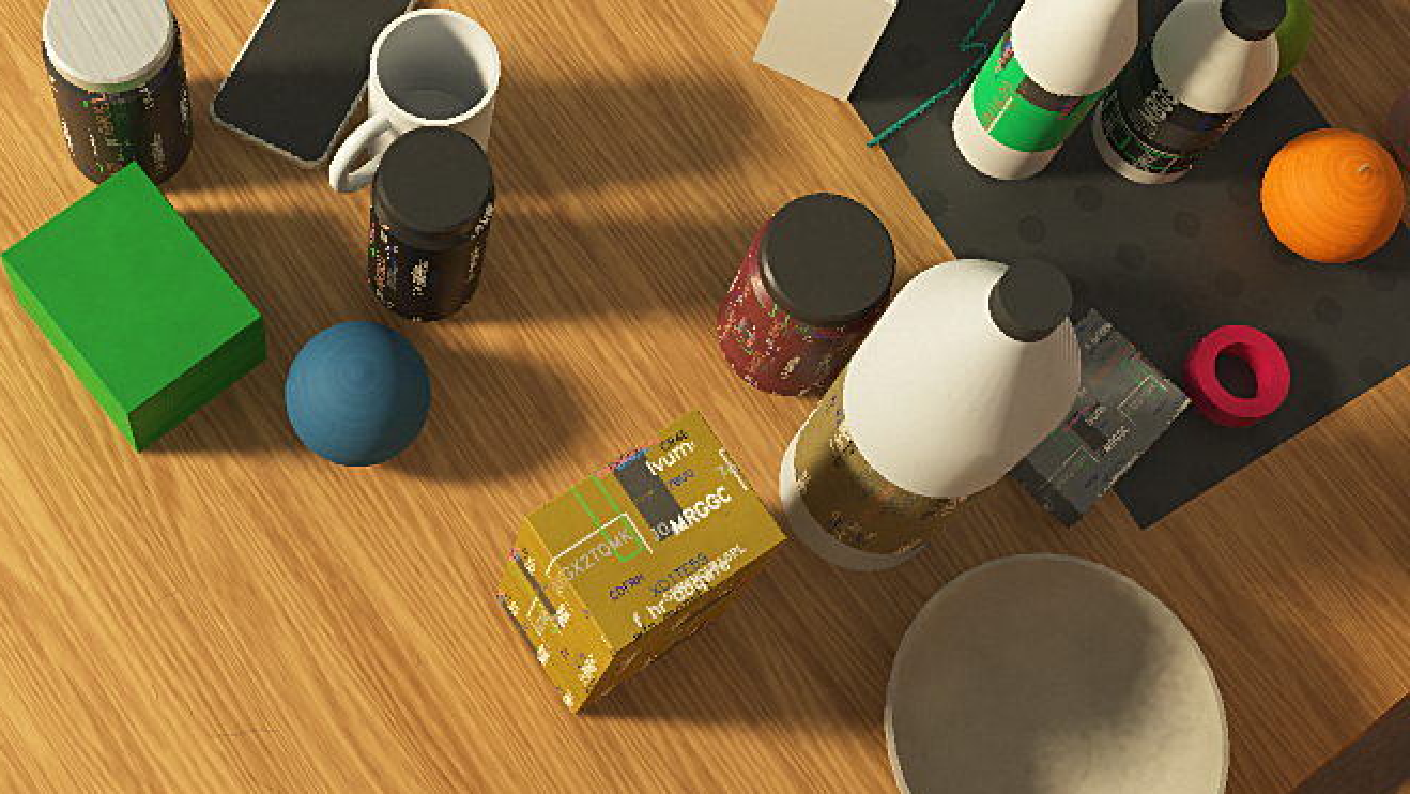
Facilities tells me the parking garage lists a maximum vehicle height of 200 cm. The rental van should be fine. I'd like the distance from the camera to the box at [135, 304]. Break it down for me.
True size ≈ 12.2 cm
Edge pixels: (63, 210), (211, 398)
Apparent size = √((211 - 63)² + (398 - 210)²) = 239 px
Focal length ≈ 2200 px
Depth = focal length · true size / apparent size = 2200 · 12.2 / 239 = 112.3 cm
